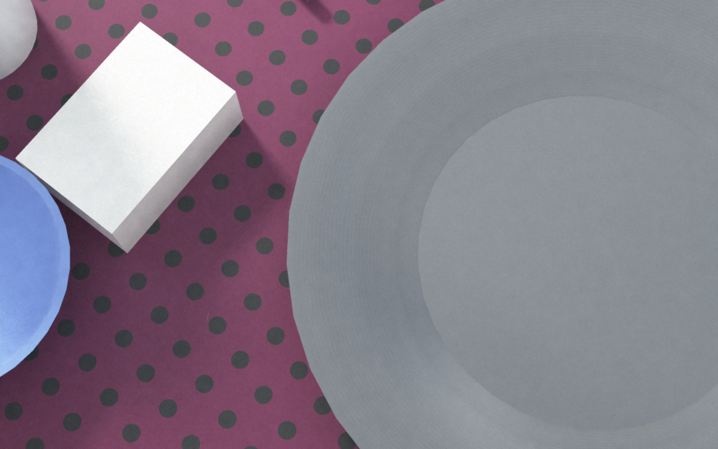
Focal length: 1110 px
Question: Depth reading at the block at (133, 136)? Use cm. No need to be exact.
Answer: I'd estimate 40 centimeters.

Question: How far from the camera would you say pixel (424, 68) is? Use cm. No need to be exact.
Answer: Close to 42 centimeters.

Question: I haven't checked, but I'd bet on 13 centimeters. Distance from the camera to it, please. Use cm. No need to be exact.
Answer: 42 centimeters, roughly.

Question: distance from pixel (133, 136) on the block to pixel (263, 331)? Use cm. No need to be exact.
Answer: Straight line: 9 centimeters.

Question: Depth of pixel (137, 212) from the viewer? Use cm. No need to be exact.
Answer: Roughly 40 centimeters.

